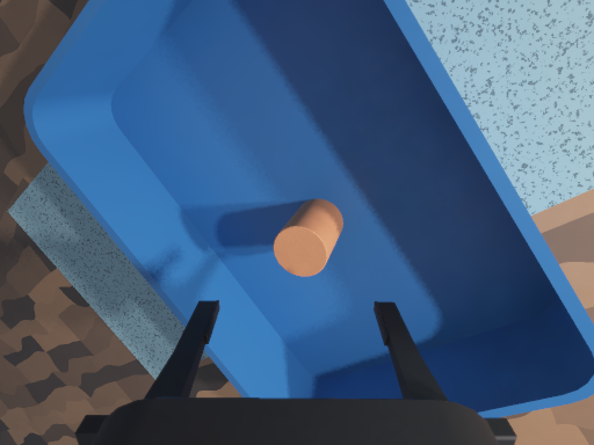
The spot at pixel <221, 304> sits 26cm from the camera.
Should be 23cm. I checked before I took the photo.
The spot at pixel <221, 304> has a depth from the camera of 23cm.
